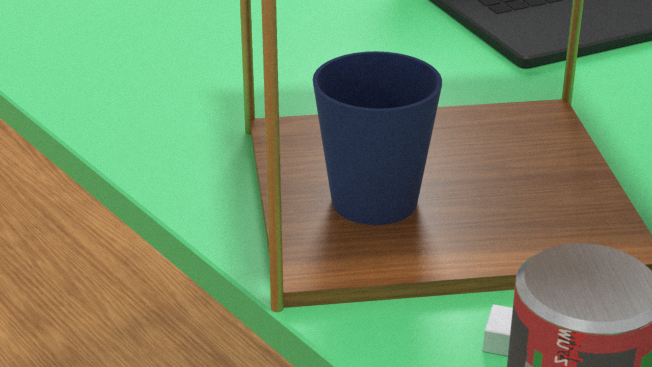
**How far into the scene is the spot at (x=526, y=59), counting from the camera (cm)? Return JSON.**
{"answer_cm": 105.1}

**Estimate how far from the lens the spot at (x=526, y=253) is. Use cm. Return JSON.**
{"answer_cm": 80.3}

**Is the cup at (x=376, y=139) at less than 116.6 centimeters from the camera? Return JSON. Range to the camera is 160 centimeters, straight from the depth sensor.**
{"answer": false}

